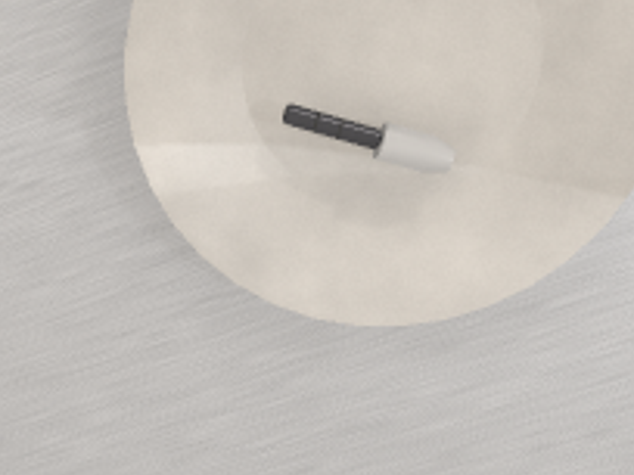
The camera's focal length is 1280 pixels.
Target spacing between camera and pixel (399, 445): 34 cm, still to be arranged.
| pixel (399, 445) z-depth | 44.2 cm |
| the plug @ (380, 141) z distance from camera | 39.3 cm |
